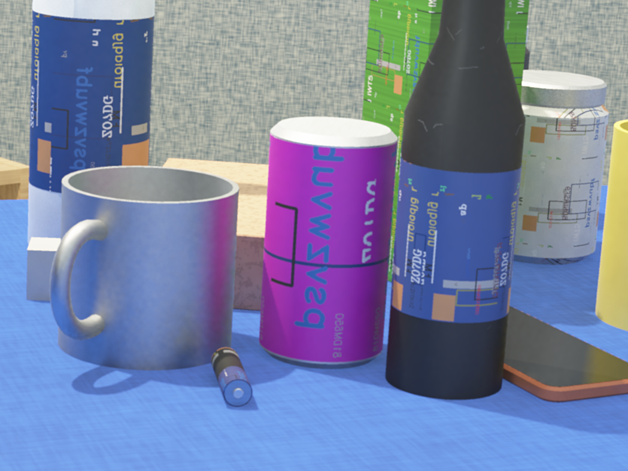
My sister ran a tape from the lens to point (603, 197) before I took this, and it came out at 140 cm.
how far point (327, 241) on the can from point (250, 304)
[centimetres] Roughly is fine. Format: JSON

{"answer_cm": 13}

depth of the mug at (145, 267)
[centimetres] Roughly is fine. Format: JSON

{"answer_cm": 88}

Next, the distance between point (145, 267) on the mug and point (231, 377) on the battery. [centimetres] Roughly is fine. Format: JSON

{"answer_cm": 8}

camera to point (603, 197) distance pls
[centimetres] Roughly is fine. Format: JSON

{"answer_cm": 140}

